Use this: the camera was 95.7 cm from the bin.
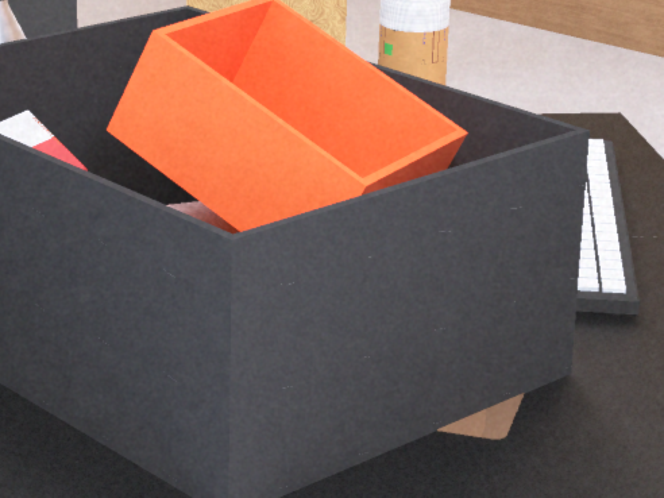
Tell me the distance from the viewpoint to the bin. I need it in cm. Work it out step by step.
Distance from the camera = 95.7 cm, as given
So the depth is 95.7 cm.
